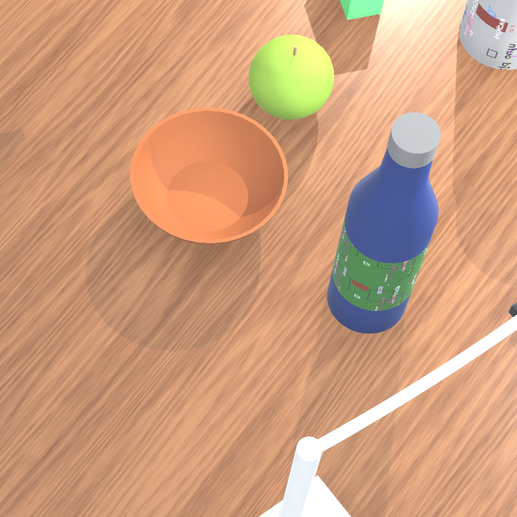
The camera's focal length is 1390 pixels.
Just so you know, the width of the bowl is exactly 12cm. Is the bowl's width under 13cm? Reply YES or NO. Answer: YES
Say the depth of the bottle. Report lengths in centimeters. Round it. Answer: Depth: 90cm.
